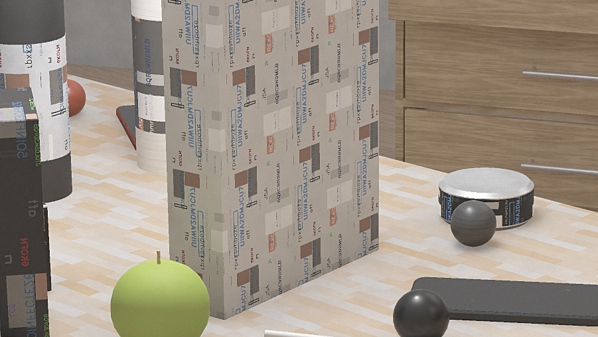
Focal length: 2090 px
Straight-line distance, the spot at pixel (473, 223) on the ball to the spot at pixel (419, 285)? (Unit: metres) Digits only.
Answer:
0.1
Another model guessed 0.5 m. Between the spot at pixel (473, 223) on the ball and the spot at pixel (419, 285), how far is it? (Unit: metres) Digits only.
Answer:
0.1
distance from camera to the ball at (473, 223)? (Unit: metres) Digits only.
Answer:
1.8
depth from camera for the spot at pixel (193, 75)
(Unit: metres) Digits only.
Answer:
1.6
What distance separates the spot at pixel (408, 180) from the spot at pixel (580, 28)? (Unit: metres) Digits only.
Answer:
1.4
